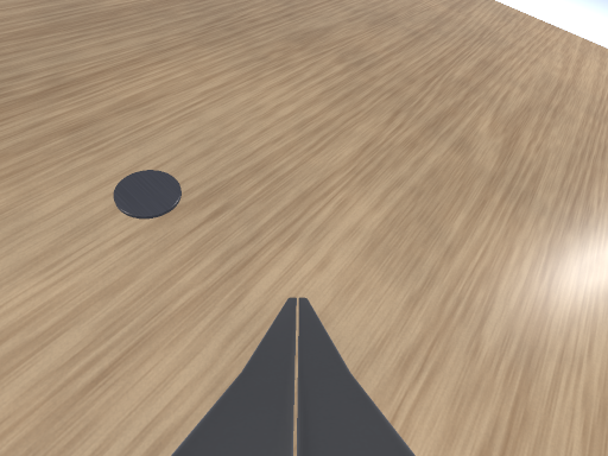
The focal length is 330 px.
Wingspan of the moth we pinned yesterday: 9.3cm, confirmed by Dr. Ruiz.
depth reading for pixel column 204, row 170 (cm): 15
